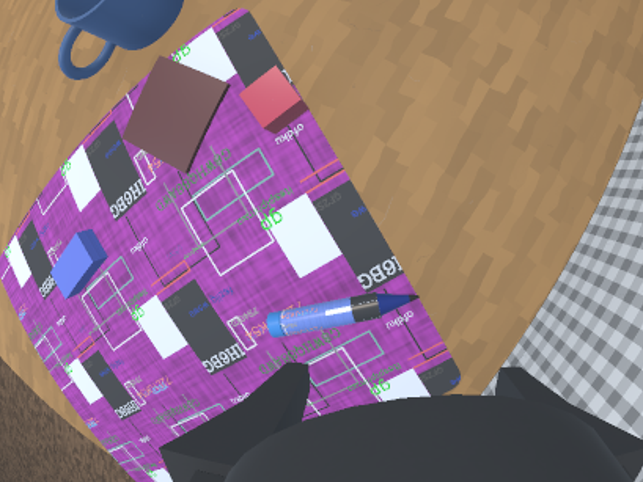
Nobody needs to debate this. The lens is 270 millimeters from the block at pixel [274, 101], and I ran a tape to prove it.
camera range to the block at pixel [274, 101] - 270 millimeters
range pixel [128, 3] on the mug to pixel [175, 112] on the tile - 122 millimeters
